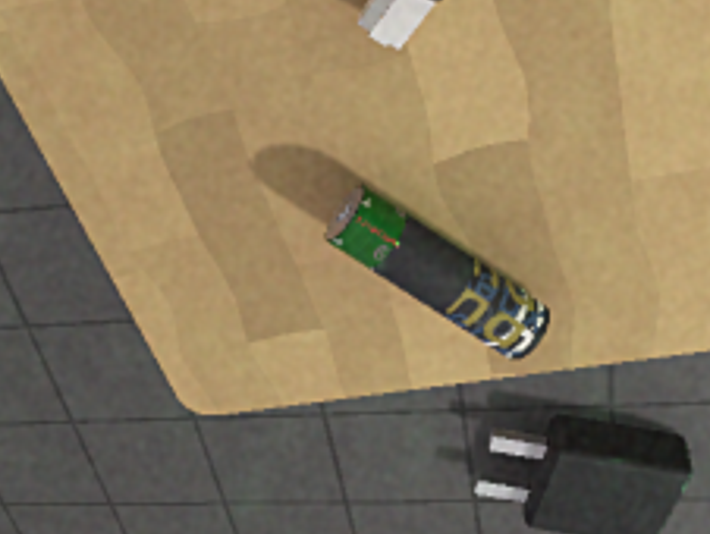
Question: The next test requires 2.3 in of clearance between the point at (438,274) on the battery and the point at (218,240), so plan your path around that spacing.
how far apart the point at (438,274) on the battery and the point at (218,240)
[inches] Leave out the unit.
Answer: 2.6

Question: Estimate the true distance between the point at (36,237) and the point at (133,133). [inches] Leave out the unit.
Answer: 2.1

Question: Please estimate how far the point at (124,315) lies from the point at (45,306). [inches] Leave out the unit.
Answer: 1

